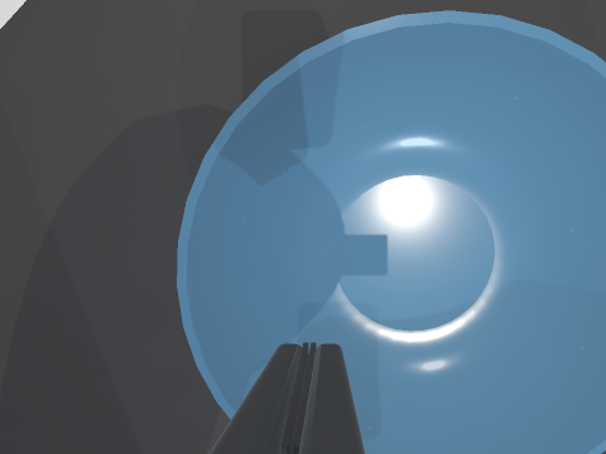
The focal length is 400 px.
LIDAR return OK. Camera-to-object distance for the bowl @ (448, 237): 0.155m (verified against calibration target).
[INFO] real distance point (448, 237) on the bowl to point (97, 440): 0.183m.
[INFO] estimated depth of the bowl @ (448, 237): 0.155m.
